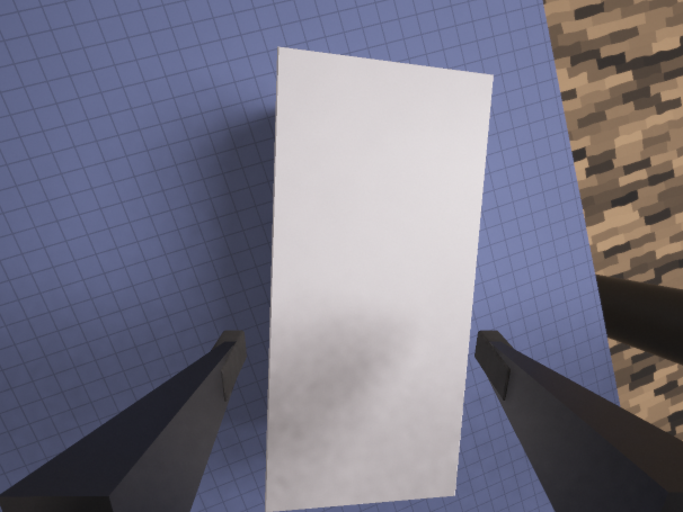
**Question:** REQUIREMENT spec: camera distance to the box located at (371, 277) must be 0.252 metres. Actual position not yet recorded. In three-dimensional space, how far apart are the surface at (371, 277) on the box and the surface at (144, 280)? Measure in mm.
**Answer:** About 179 mm.

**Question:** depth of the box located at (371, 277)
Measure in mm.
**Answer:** About 186 mm.

